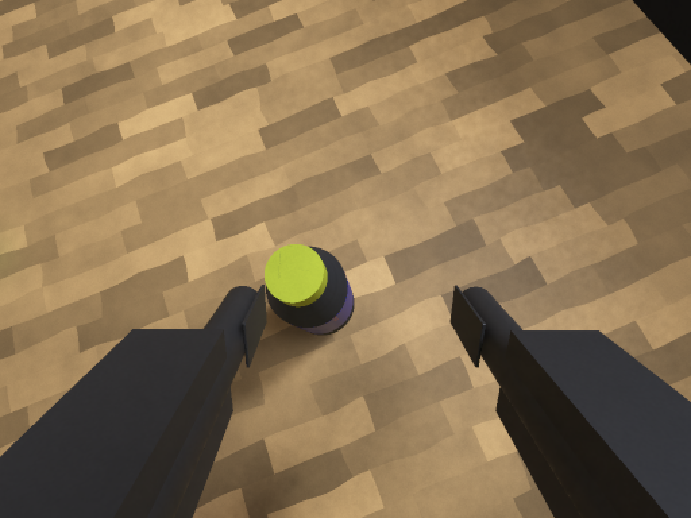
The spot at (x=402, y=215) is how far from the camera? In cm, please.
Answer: 28.5
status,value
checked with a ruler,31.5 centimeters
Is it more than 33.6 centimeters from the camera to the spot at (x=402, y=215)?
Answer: no
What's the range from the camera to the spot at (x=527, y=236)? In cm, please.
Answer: 30
